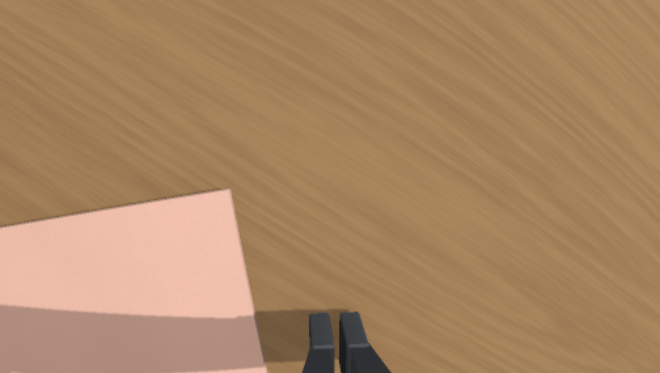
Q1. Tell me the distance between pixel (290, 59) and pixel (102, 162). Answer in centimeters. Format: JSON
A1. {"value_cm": 5.6}

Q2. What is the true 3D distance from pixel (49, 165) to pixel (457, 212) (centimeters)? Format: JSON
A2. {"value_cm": 11.2}

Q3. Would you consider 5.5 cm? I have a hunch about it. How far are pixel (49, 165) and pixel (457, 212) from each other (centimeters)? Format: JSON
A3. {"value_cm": 11.2}

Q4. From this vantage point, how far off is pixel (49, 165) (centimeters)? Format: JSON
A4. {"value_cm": 11.7}

